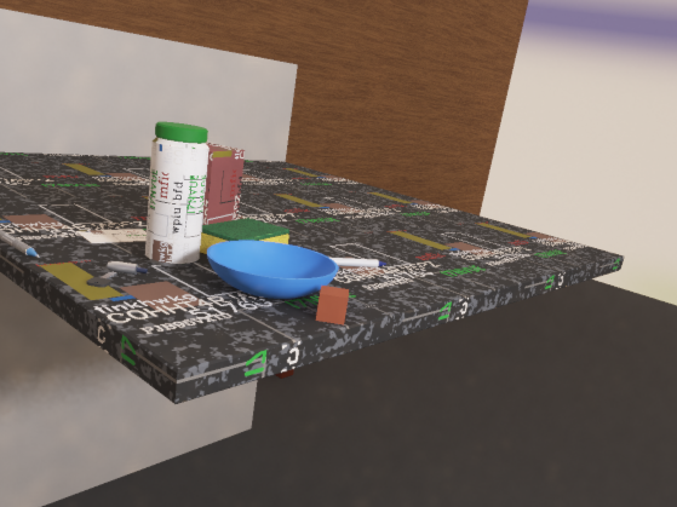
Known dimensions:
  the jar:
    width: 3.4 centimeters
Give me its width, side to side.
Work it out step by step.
True size = 3.4 cm (as stated)
Answer: 3.4 cm
